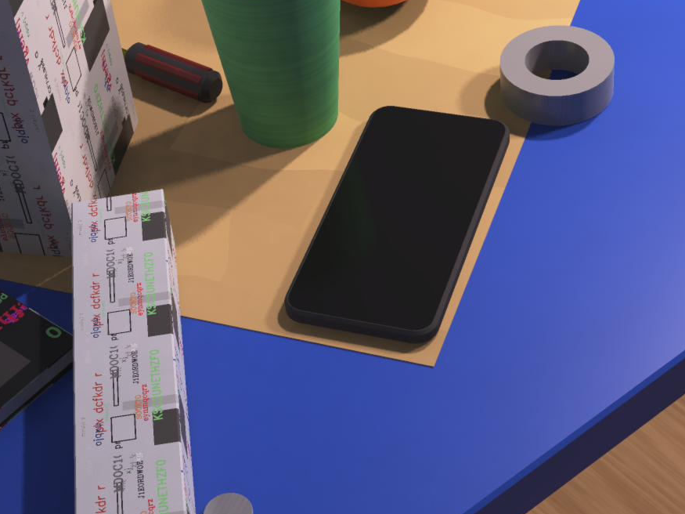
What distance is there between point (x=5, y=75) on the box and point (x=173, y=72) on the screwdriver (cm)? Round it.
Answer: Just about 16 centimeters.
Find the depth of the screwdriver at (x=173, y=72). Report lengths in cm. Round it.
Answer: I'd estimate 86 centimeters.
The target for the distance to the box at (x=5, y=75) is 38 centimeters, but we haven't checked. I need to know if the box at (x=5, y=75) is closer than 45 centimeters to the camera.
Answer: No.
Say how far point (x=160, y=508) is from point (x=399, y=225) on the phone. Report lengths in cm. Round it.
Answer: It's about 20 centimeters.
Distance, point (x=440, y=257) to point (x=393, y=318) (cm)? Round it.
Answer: Estimated: 4 centimeters.
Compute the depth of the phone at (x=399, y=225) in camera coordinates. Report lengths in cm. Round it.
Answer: 77 centimeters from the camera.
